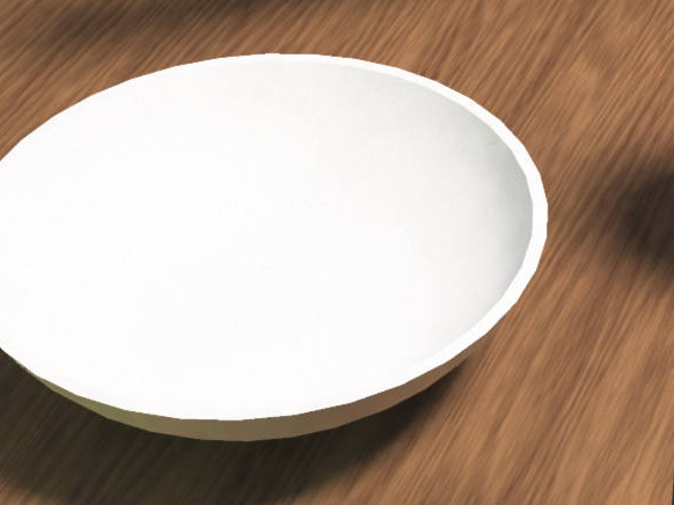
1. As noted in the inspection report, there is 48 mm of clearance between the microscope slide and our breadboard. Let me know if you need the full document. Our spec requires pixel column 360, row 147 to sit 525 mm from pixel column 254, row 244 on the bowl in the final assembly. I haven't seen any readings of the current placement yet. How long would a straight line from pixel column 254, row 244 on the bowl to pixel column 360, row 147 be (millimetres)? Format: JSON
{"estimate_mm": 35}
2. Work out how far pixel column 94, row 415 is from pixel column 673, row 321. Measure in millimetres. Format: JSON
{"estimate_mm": 129}
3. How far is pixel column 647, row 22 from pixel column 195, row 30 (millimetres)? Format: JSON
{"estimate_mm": 124}
